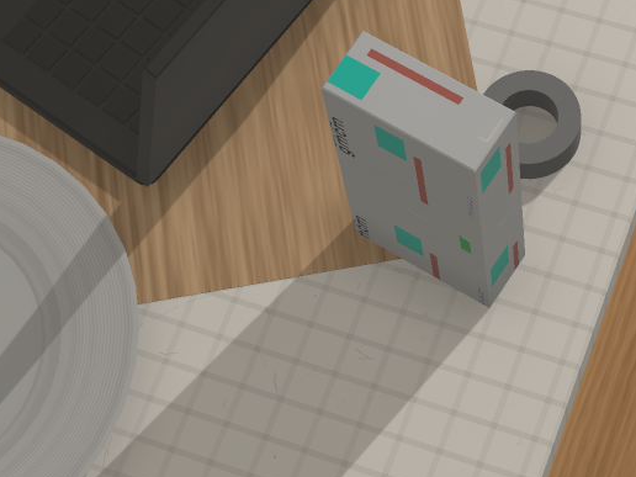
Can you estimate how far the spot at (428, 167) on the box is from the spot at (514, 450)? roughly 6.9 inches
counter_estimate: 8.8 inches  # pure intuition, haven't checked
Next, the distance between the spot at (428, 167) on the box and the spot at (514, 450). roughly 6.9 inches
